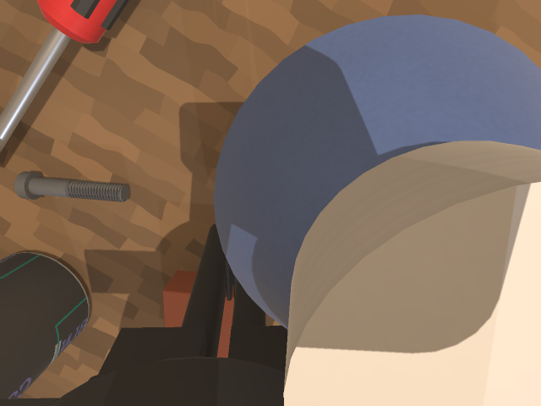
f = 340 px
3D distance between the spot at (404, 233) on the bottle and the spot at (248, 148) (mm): 34
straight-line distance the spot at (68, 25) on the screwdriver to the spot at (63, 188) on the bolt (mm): 66
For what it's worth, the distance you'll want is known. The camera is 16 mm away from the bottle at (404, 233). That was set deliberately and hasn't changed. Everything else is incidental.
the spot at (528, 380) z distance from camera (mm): 18
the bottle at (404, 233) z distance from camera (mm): 16
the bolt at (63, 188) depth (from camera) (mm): 137
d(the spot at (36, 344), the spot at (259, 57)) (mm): 134
